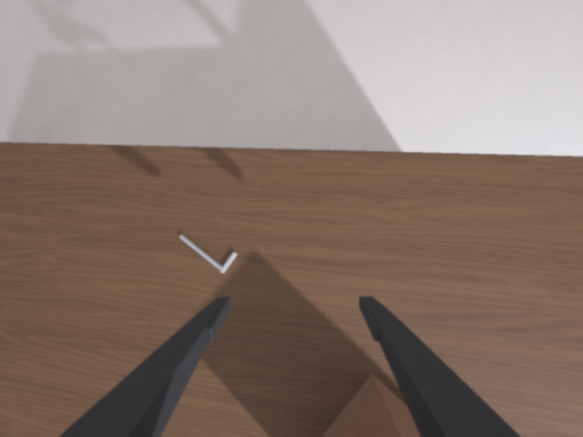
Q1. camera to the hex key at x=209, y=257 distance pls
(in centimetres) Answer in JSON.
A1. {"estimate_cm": 23.2}

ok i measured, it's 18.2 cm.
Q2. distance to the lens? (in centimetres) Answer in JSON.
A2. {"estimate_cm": 18.2}

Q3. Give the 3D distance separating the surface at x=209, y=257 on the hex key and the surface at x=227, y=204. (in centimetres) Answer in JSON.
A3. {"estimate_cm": 4.5}

